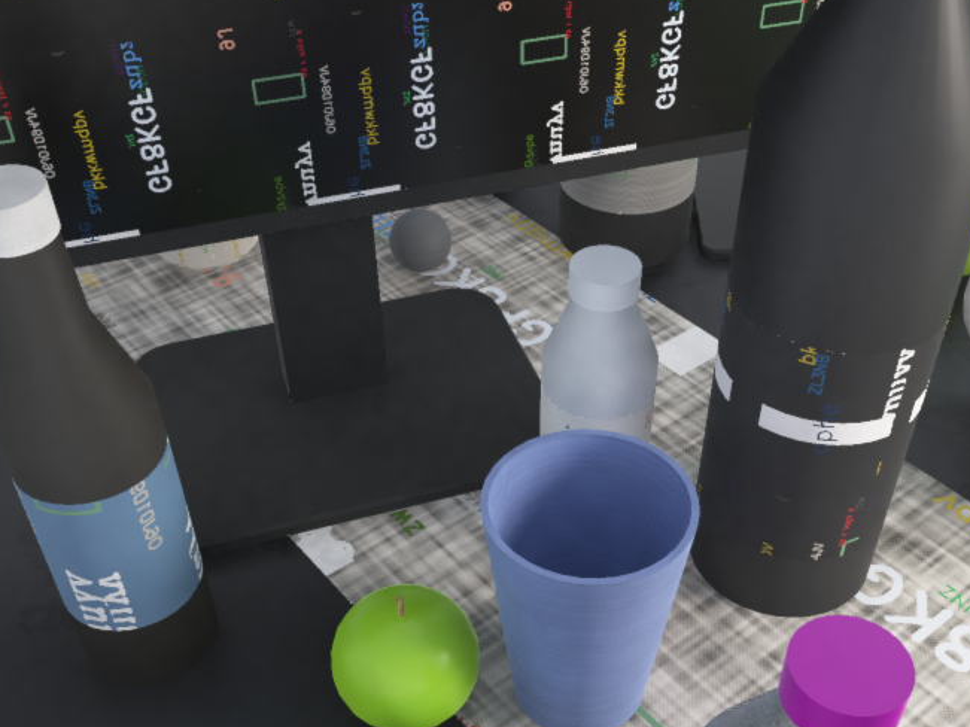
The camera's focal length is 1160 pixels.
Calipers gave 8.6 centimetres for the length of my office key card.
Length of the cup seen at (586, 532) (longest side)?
12.5 centimetres
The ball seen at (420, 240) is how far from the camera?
72 centimetres
